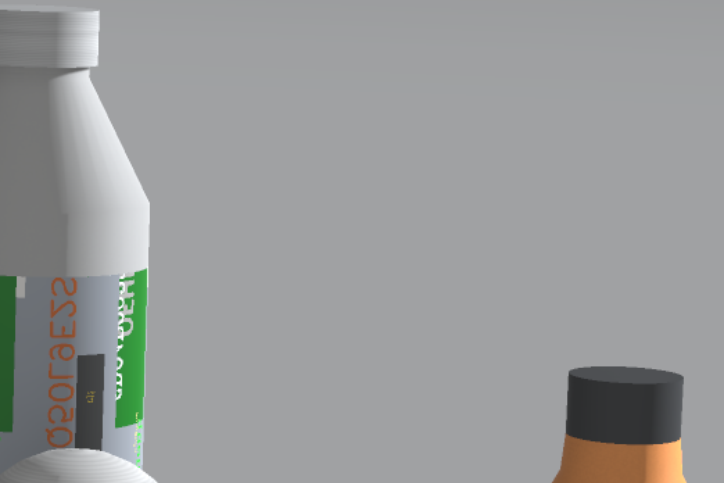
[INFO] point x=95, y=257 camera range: 33.1 in
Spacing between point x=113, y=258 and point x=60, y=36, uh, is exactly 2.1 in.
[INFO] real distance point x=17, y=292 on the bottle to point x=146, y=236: 1.5 in
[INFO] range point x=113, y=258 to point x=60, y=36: 2.1 in
